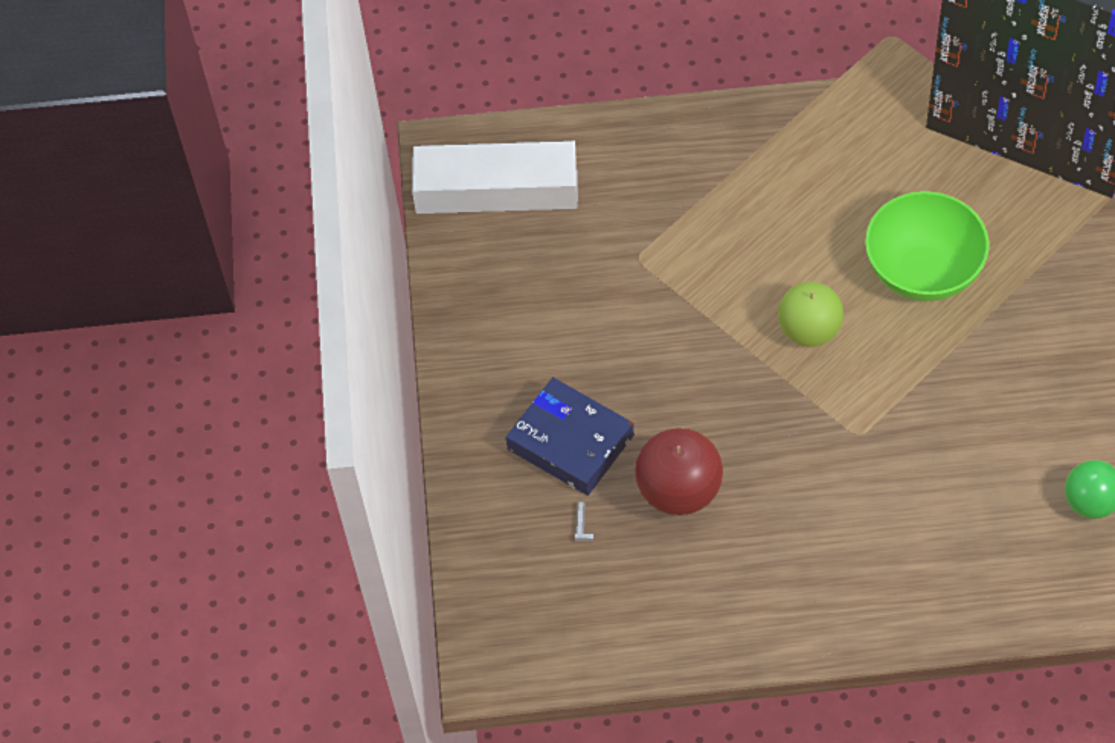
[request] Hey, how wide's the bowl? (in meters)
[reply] 0.12 m
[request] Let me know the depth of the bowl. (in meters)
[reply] 2.57 m
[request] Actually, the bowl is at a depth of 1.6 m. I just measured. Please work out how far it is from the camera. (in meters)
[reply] 1.6 m
